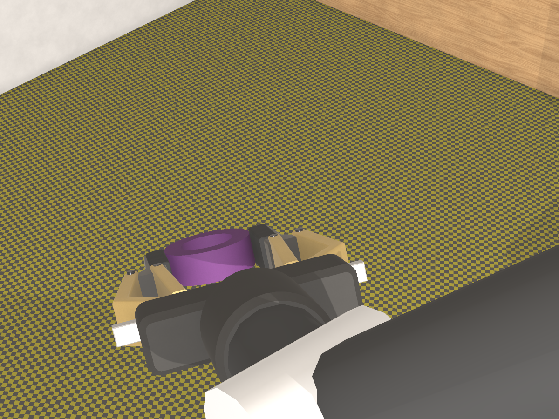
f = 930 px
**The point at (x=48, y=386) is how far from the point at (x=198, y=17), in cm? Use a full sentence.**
Between the point at (x=198, y=17) and the point at (x=48, y=386), the distance is 169 centimeters.

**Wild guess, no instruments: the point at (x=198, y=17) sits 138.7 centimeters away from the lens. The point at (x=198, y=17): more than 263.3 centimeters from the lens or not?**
Yes

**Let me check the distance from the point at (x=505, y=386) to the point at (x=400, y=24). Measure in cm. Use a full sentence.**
As the crow flies, the point at (x=505, y=386) to the point at (x=400, y=24) is 303.8 centimeters.

